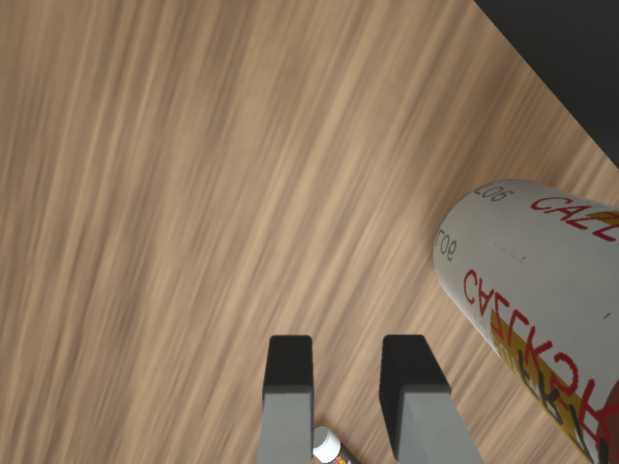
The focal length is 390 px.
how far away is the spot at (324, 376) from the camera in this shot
Approximately 204 mm.
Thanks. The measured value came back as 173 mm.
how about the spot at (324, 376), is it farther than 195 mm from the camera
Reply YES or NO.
NO.
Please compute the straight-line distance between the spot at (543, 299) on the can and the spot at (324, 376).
Approximately 108 mm.
